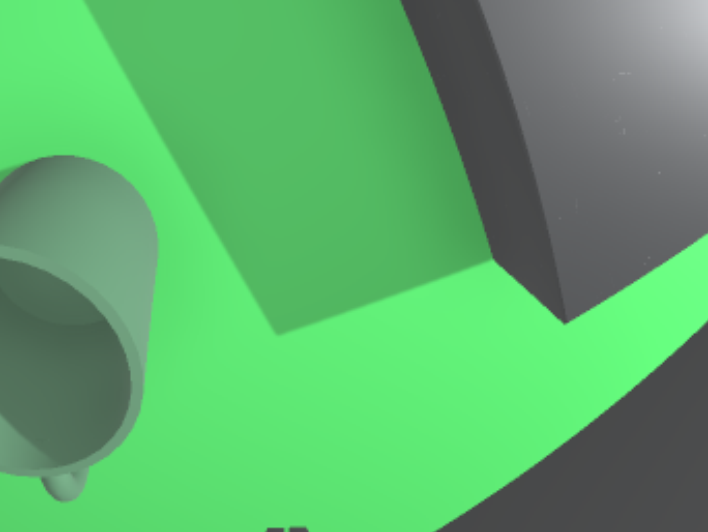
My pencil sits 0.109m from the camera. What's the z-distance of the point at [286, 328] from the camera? 0.226m.
